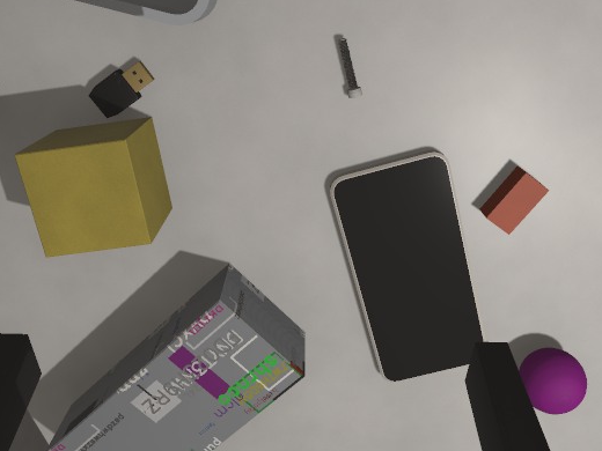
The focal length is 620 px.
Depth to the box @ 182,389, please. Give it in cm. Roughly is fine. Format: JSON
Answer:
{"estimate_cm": 35}
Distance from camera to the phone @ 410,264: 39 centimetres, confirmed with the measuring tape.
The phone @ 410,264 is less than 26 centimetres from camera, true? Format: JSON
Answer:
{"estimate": false}
